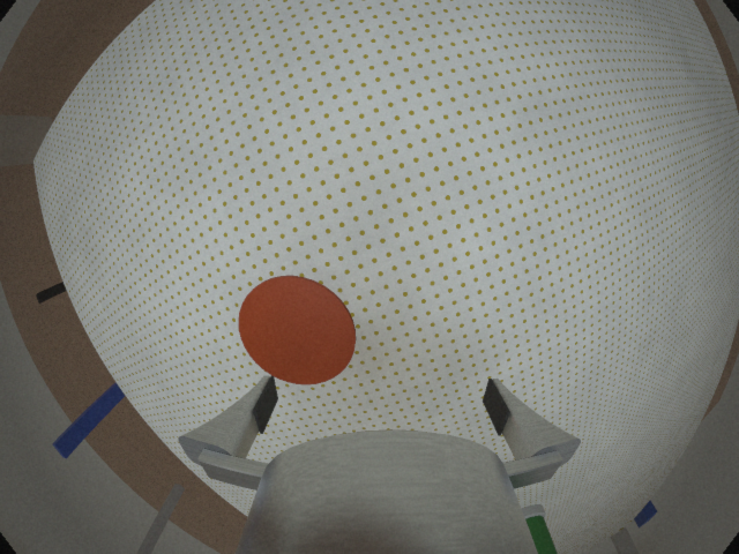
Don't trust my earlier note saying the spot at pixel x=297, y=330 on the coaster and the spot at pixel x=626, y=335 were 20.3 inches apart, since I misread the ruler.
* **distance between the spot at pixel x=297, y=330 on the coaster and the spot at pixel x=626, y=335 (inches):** 12
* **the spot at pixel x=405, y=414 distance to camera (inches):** 8.4
